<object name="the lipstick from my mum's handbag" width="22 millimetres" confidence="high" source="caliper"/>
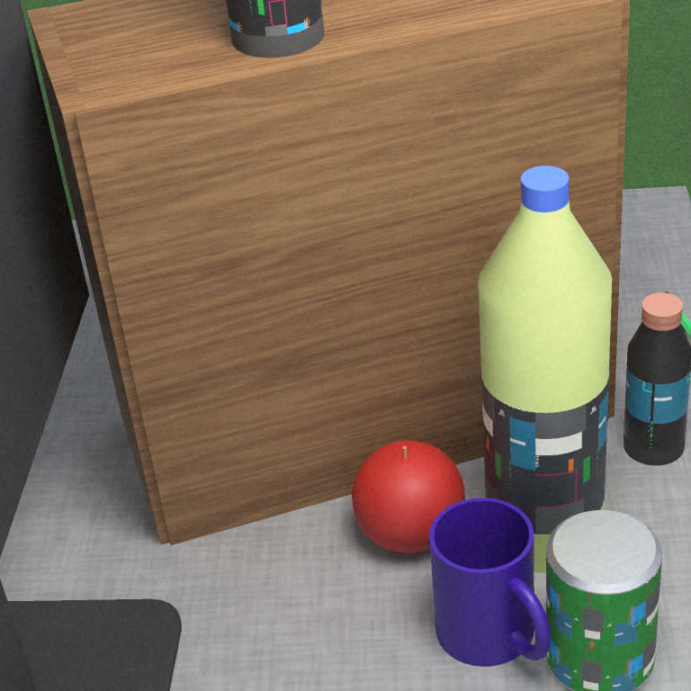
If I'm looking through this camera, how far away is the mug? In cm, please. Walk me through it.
Actual size ≈ 6.9 cm
Opposite edges: (432, 589), (533, 575)
Size in the image = √((533 − 432)² + (589 − 575)²) = 102 px
Focal length ≈ 1470 px
Distance from the camera = focal length × actual size / size in the image = 1470 × 6.9 / 102 = 99.4 cm
